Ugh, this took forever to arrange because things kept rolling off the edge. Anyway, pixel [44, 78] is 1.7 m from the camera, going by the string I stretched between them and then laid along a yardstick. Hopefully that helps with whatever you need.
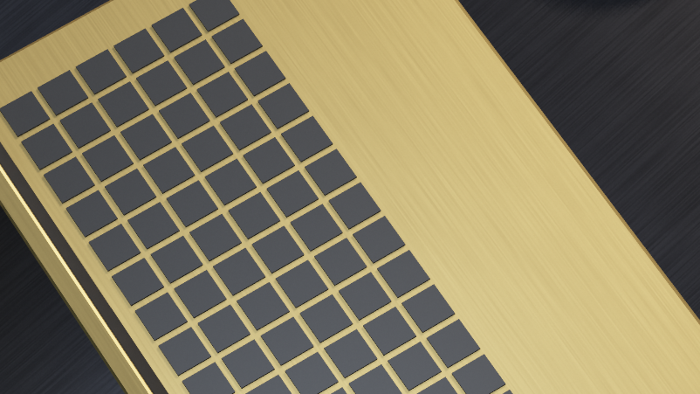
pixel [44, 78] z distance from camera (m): 1.7
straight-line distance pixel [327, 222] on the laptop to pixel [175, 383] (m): 0.1
